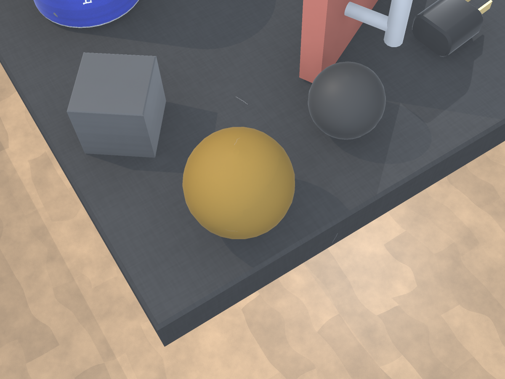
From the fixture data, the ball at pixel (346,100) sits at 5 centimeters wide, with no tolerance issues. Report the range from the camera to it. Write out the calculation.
Actual size = 5.0 cm (your figure)
Opposite edges: (312, 117), (381, 83)
Size in pixels = sqrt((381 - 312)^2 + (117 - 83)^2) = 77 px
Focal length: about 670 px
Distance from the camera = focal length * actual size / size in pixels = 670 * 5.0 / 77 = 43.5 cm
